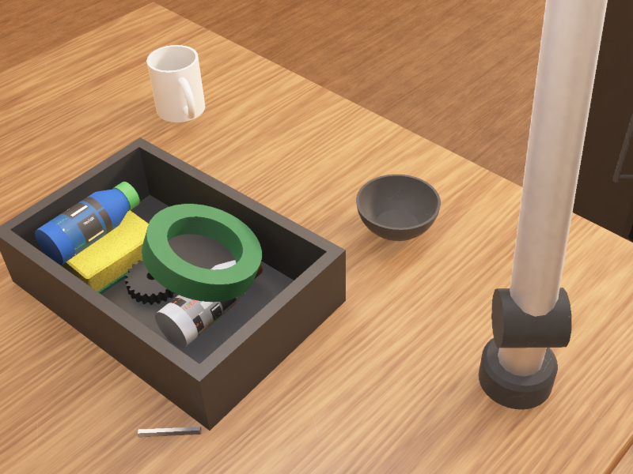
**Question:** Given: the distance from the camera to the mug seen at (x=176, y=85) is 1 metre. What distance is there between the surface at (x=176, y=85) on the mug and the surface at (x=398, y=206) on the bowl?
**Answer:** Approximately 0.322 metres.

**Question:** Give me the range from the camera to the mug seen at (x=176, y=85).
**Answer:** 1 metre.

